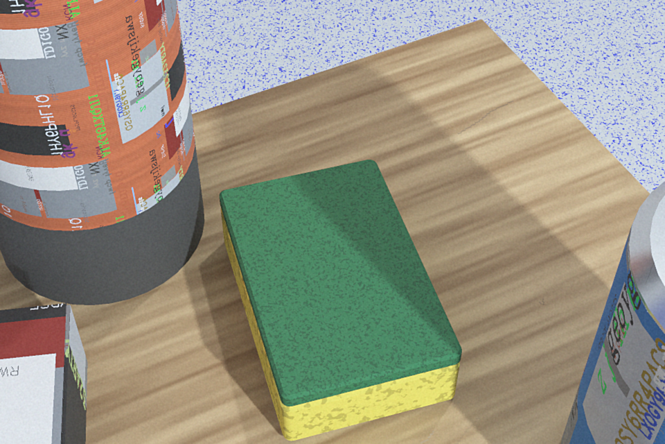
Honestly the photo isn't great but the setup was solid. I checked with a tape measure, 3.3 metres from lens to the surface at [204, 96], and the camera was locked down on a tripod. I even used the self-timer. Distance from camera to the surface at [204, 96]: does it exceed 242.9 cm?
yes
